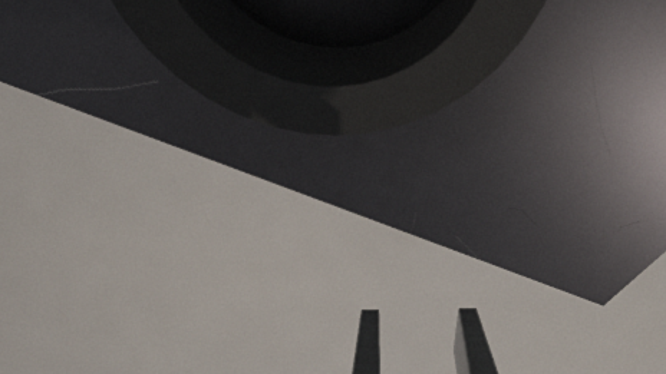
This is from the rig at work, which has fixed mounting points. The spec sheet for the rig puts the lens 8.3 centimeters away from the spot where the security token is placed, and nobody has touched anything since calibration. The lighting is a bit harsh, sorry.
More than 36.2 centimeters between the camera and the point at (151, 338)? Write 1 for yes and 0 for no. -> 0
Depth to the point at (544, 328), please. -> Around 22.9 centimeters.
